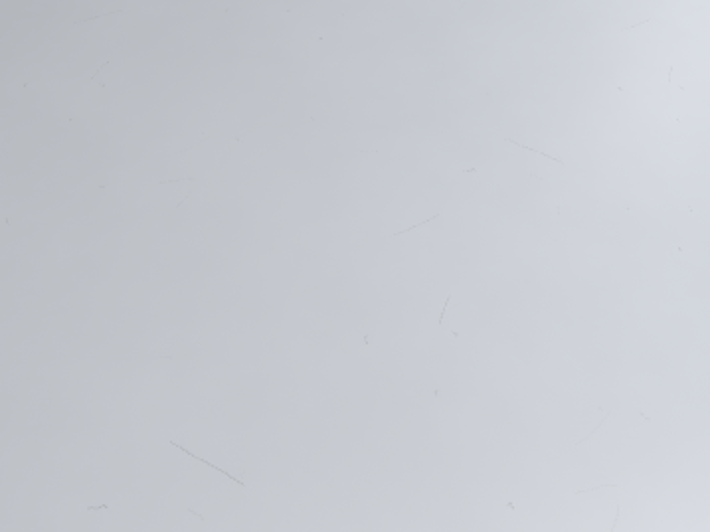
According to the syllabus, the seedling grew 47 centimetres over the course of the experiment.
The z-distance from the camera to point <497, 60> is 42.8 centimetres.
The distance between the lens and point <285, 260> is 33.4 centimetres.
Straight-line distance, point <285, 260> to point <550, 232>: 11.8 centimetres.
